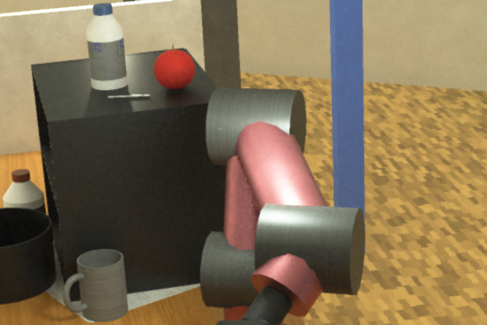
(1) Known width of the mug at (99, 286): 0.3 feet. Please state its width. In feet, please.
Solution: 0.3 feet, going by the figure you gave.
